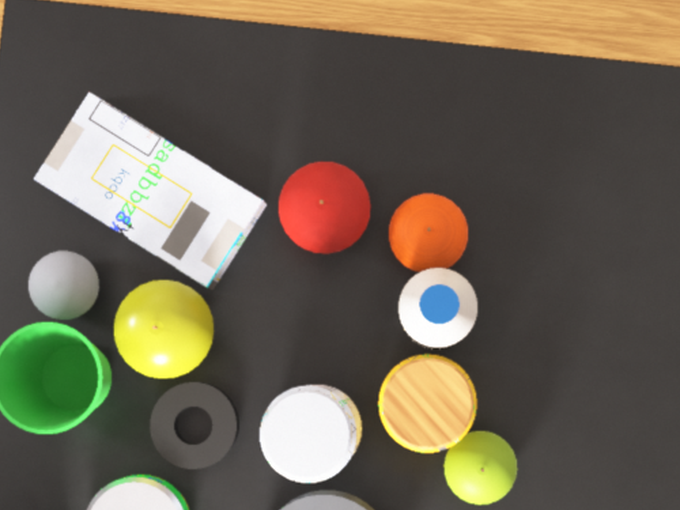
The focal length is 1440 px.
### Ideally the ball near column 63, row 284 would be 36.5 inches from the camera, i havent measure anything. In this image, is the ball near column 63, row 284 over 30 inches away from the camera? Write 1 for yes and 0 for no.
1

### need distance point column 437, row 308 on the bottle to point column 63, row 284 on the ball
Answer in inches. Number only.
12.4

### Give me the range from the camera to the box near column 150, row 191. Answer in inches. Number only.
47.4

